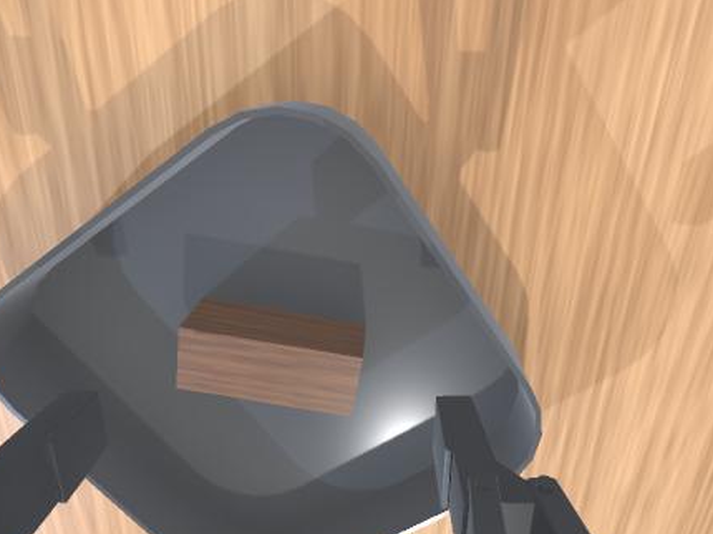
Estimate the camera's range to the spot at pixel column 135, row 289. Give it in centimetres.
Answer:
20
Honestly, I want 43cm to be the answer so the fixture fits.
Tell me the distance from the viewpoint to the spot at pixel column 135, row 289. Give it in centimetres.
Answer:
20
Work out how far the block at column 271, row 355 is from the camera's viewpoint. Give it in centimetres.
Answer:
18
